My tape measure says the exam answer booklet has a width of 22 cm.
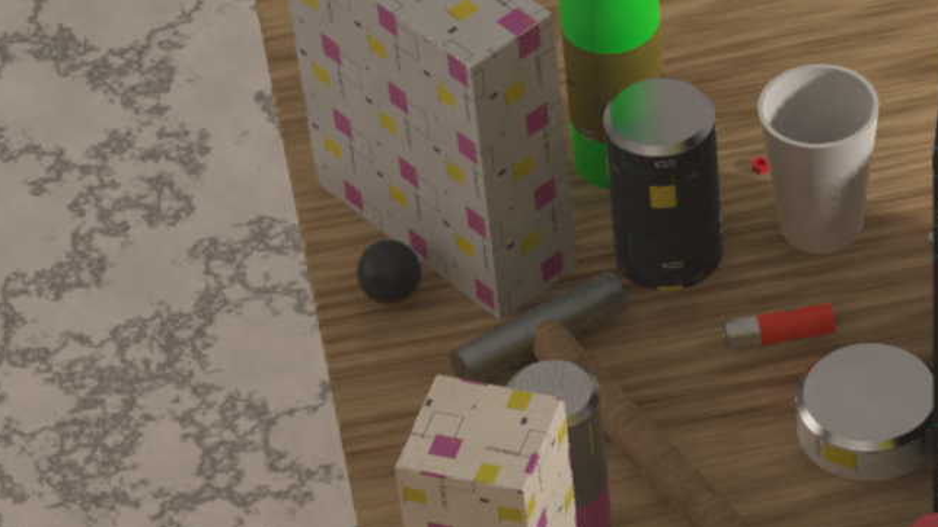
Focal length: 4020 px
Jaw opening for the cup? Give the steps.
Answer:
Distance ~ 239.4 cm
Edges: (768, 158), (871, 158)
Apparent size = 871 - 768 = 103 px
True size = distance * apparent size / focal length = 239.4 * 103 / 4020 = 6.1 cm
